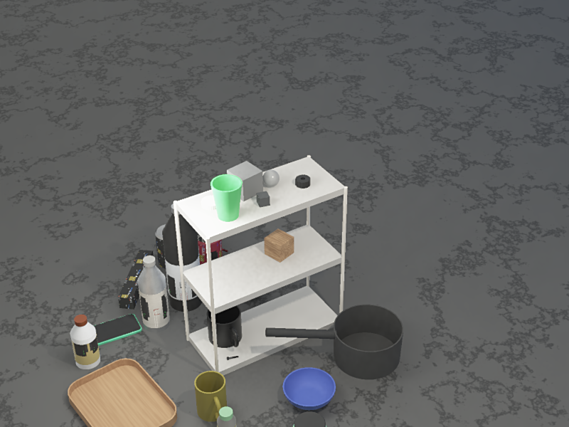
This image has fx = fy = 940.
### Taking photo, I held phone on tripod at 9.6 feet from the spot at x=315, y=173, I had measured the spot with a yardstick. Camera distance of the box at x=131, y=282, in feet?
10.8

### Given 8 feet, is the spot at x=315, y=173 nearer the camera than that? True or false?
False.

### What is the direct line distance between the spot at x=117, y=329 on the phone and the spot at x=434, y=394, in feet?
3.5

